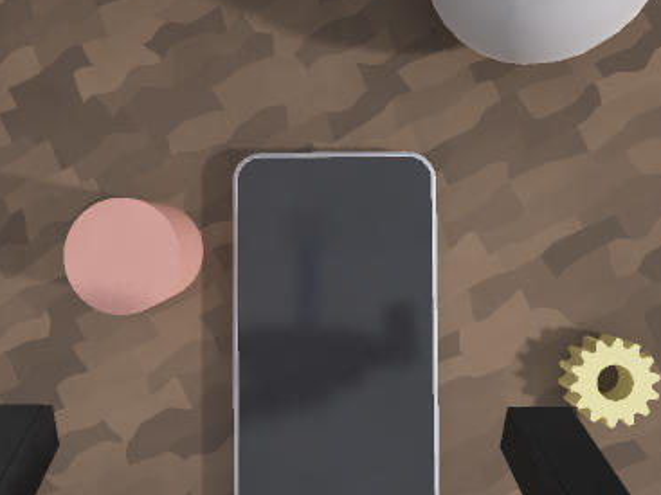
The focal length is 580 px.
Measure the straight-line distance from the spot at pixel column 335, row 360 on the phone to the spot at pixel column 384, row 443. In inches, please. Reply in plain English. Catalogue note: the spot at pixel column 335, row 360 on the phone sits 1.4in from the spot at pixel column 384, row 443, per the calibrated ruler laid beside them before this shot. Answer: 1.4in
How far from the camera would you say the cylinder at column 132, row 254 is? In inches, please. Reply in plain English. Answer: Depth: 7.2in.
